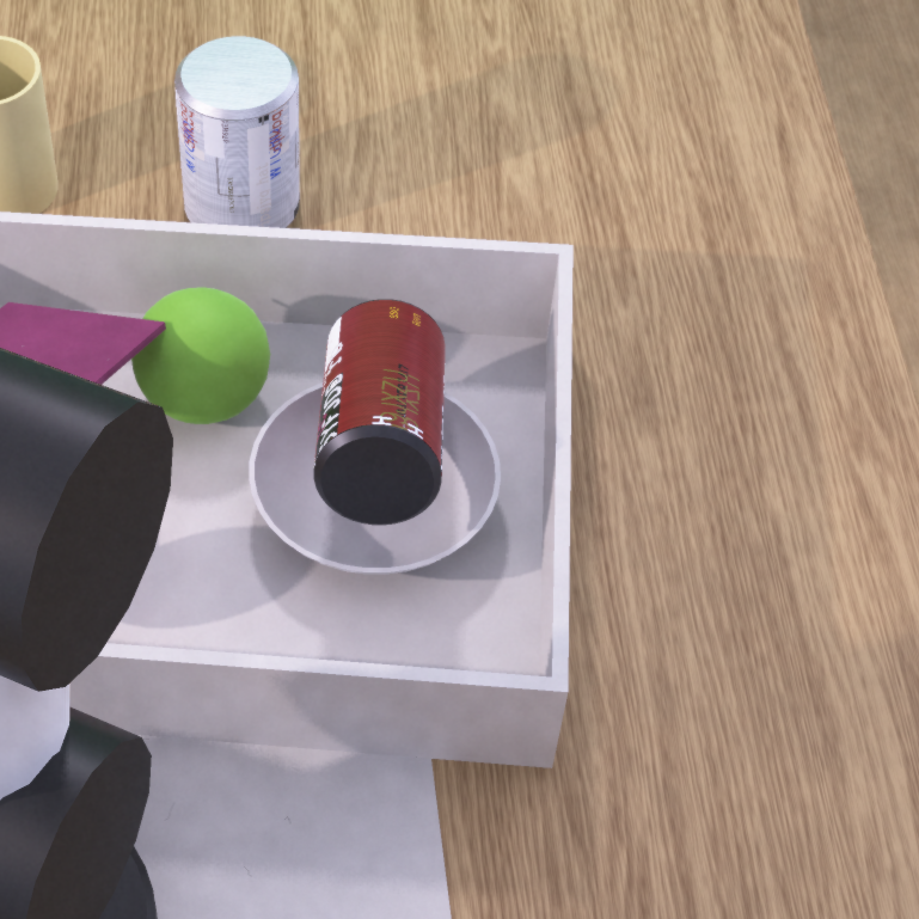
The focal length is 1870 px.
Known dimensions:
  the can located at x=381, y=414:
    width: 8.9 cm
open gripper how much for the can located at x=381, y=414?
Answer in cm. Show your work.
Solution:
True size = 8.9 cm (from the question)
There's nothing to calculate: the width is 8.9 cm.
